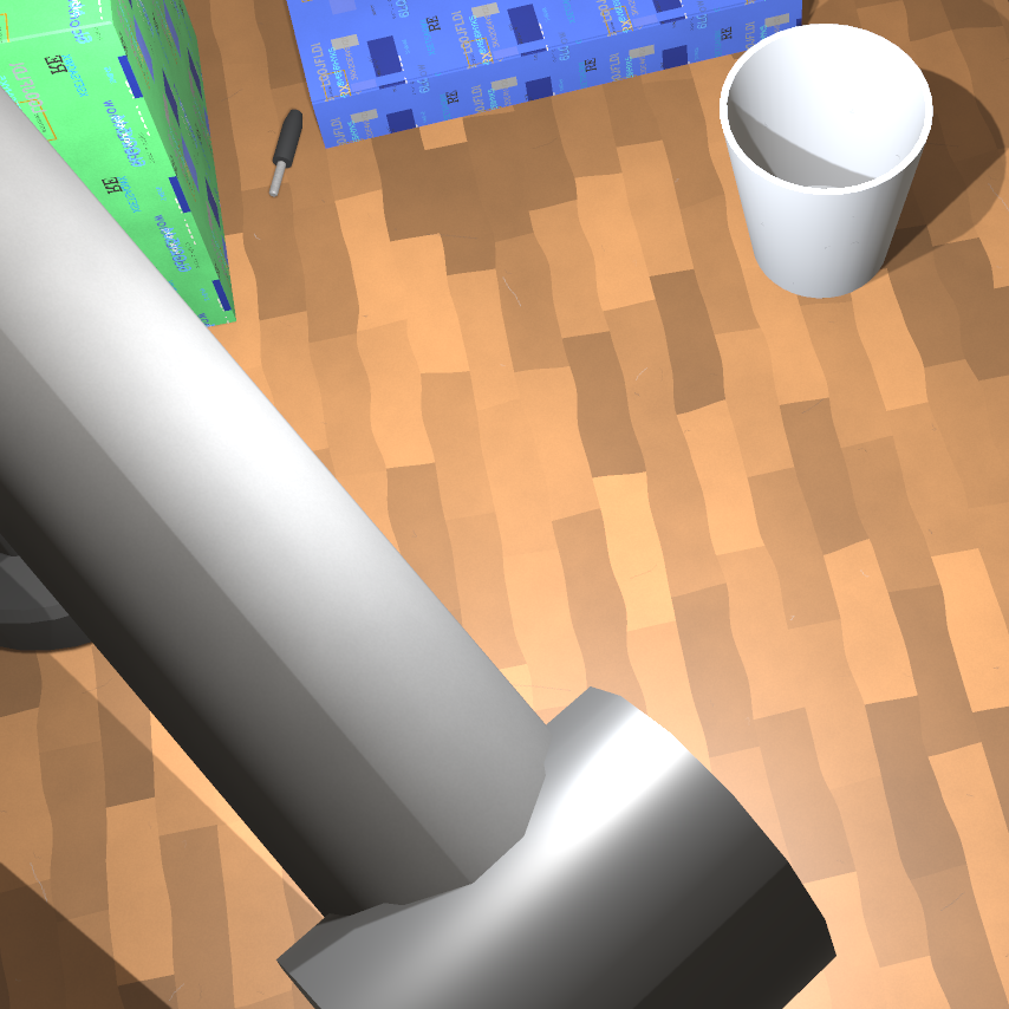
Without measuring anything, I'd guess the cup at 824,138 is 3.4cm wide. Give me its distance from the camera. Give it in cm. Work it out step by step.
Real size ≈ 8.2 cm
Opposite edges: (736, 181), (927, 134)
Size in the image = √((927 − 736)² + (181 − 134)²) = 197 px
Focal length ≈ 2090 px
Depth = focal length × real size / size in the image = 2090 × 8.2 / 197 = 87.0 cm
